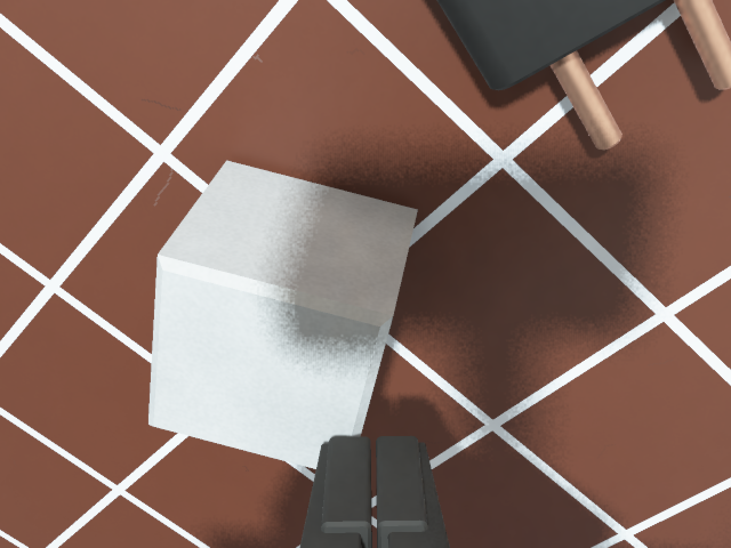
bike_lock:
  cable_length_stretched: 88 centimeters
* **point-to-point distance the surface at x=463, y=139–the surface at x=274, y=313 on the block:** 5 centimeters
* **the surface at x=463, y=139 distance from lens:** 14 centimeters
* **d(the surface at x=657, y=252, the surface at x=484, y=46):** 6 centimeters
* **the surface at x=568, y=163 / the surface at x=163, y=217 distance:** 8 centimeters
